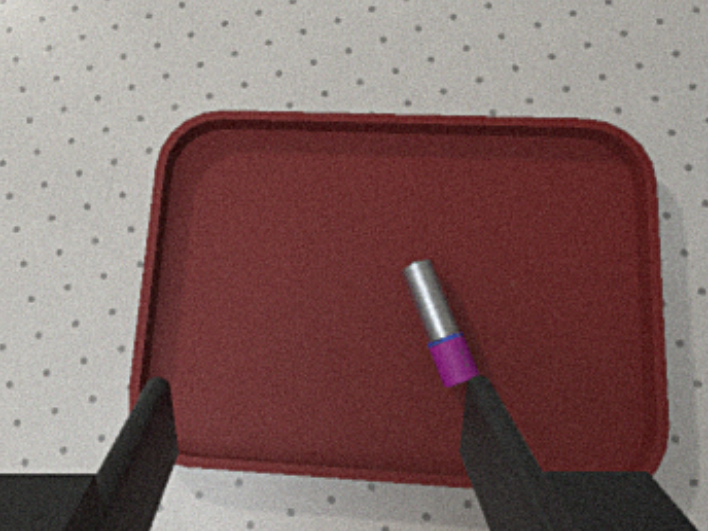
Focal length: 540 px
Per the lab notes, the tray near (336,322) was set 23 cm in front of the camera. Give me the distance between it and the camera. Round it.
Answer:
23 cm
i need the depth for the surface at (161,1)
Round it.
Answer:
27 cm
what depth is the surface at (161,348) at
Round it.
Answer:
23 cm
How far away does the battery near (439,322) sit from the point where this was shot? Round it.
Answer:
22 cm
